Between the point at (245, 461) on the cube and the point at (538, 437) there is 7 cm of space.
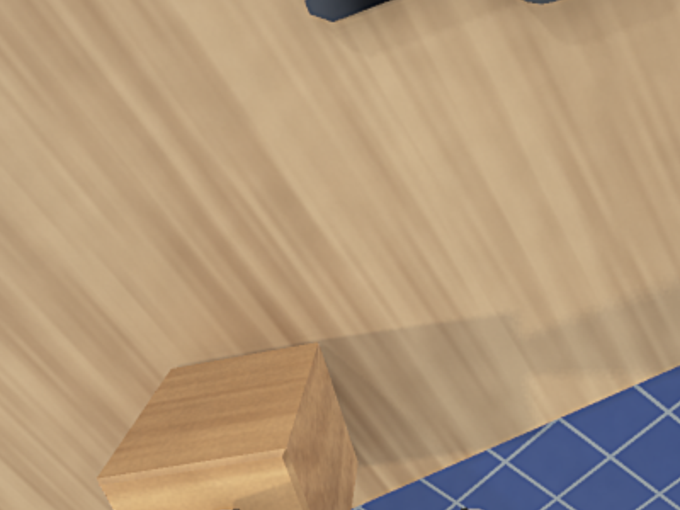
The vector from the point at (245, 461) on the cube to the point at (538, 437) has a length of 7 cm.
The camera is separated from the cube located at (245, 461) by 10 cm.
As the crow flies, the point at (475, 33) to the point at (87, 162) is 8 cm.
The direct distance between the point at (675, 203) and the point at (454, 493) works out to 9 cm.
